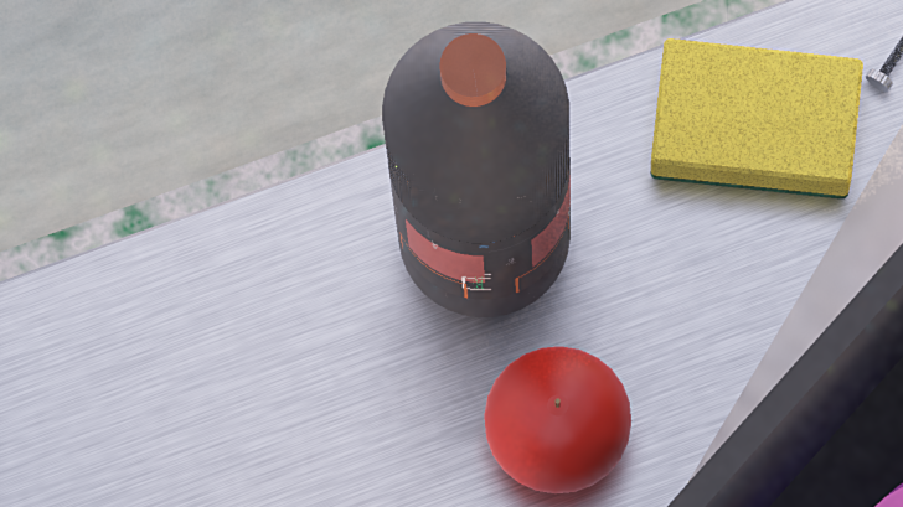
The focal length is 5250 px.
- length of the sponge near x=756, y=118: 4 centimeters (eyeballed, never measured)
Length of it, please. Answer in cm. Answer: 10
